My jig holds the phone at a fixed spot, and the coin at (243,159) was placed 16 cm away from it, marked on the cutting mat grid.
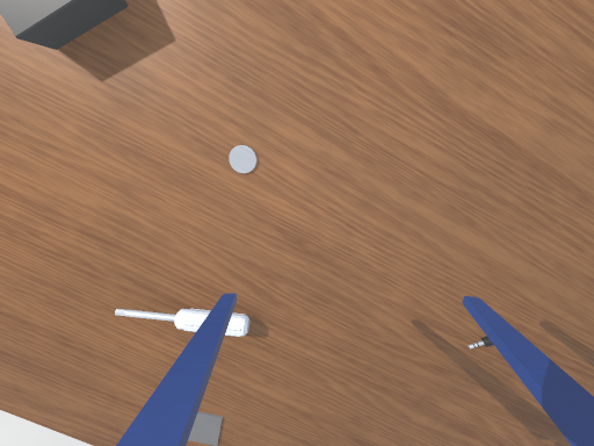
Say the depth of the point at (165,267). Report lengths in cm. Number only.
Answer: 19
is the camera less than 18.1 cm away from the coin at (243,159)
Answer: Yep
